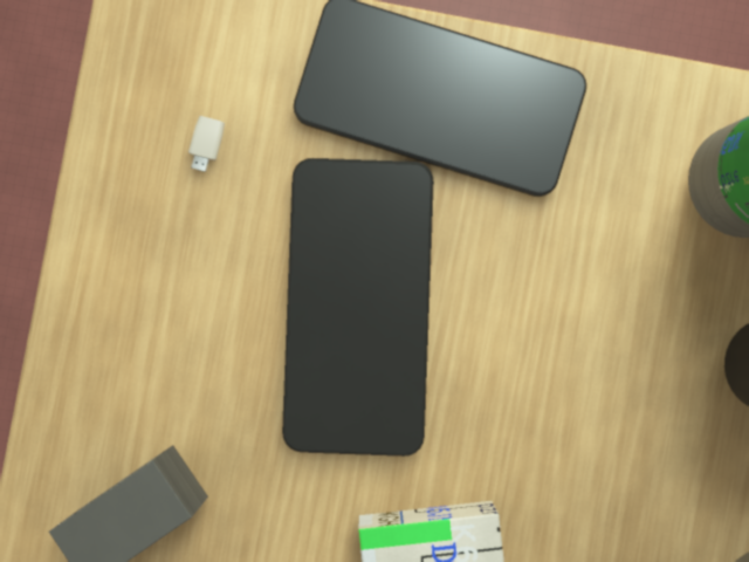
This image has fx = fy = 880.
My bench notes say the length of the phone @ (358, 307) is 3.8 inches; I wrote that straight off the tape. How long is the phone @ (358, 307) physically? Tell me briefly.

3.8 inches end to end.

